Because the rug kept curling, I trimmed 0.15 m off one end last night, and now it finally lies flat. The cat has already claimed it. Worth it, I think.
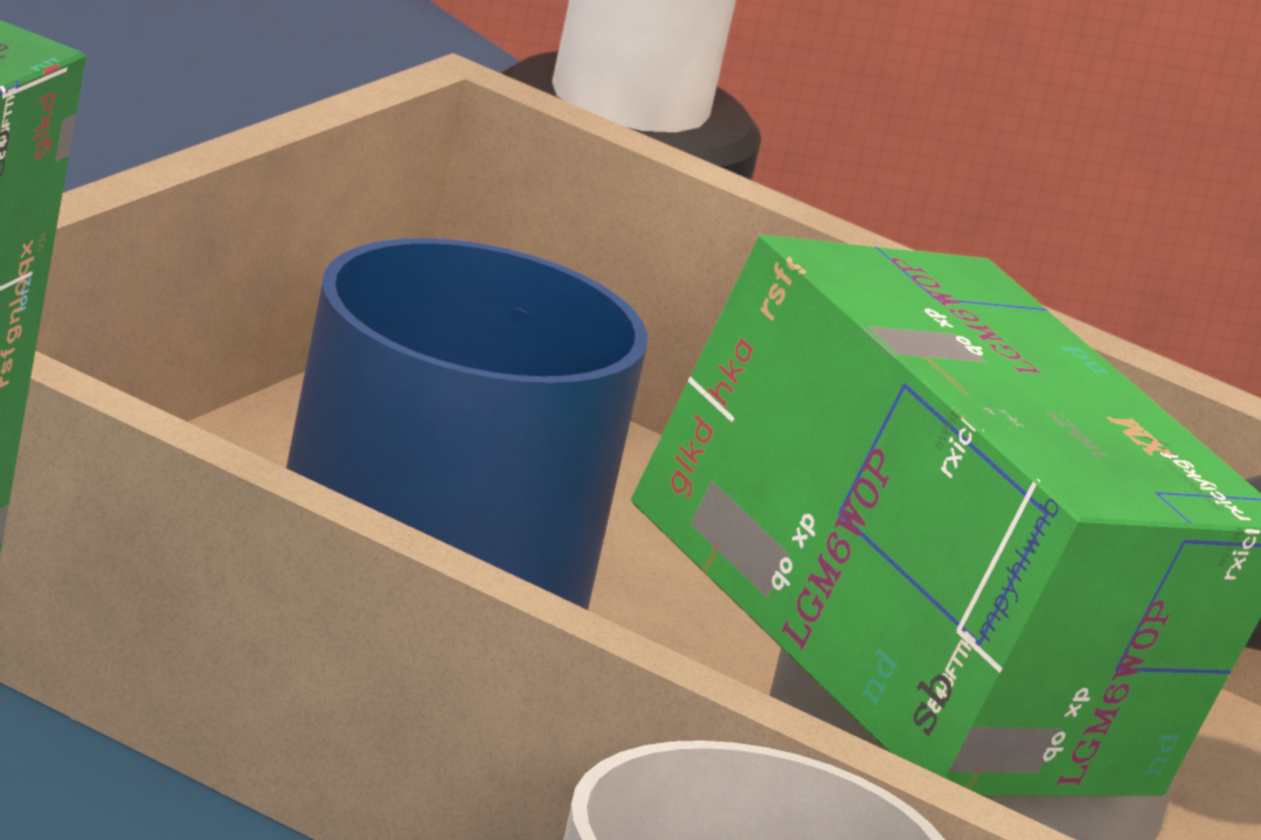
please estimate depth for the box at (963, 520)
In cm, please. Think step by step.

True size ≈ 14.0 cm
Edges: (720, 317), (1199, 729)
Size in the image = √((1199 − 720)² + (729 − 317)²) = 632 px
Focal length ≈ 5420 px
Distance = focal length × true size / size in the image = 5420 × 14.0 / 632 = 120.1 cm
